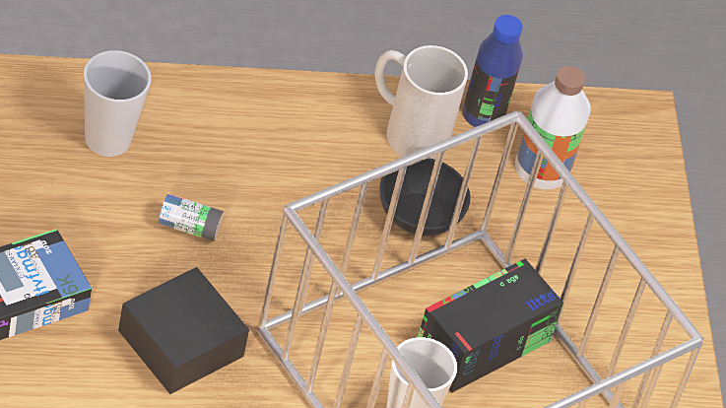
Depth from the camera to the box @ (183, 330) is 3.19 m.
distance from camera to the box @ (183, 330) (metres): 3.19
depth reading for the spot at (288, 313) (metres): 3.27
